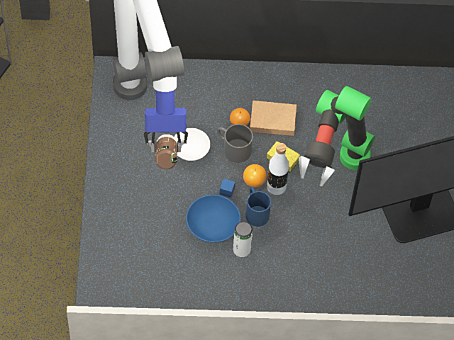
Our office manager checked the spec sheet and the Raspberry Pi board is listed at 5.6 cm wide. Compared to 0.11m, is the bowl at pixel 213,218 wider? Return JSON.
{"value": true}
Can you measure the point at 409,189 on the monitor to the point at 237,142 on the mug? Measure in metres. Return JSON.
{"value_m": 0.6}
